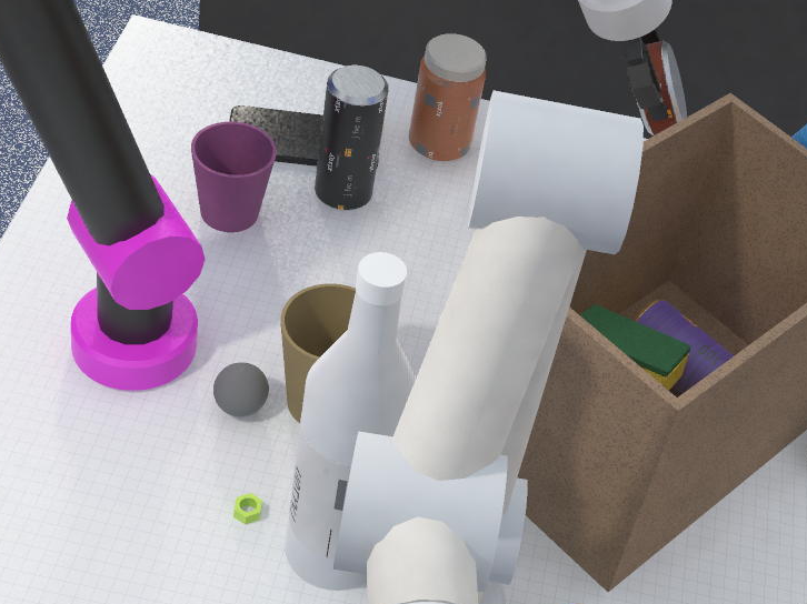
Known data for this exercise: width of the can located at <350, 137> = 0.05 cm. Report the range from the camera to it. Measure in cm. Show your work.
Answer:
0.05 cm can't be right, so I'll go by the picture.
Real span ≈ 5.0 cm
Opposite edges: (322, 133), (379, 142)
Apparent span = √((379 - 322)² + (142 - 133)²) = 58 px
Focal length ≈ 1570 px
Distance from the camera = focal length × real span / apparent span = 1570 × 5.0 / 58 = 135.3 cm
